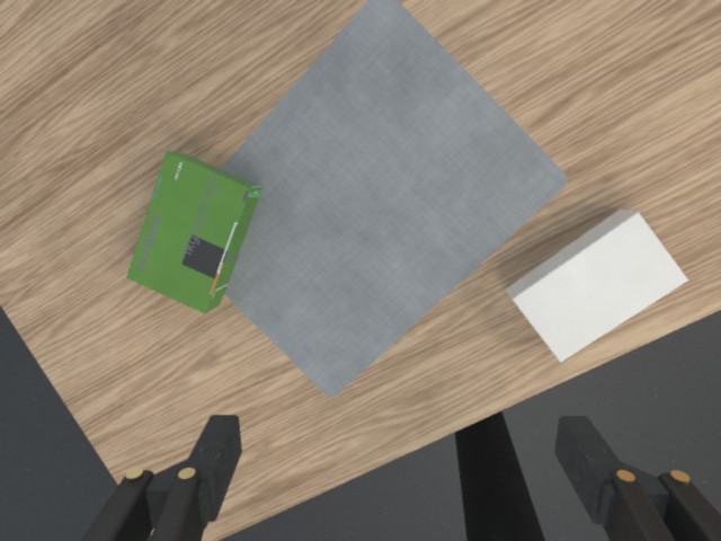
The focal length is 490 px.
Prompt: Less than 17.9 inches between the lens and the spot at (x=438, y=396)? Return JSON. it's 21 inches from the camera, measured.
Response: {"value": false}

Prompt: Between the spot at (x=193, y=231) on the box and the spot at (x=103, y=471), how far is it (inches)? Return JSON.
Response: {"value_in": 54.5}

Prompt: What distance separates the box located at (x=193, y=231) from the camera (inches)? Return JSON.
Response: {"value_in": 19.5}

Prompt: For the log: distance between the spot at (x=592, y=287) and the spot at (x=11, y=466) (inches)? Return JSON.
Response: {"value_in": 72.7}

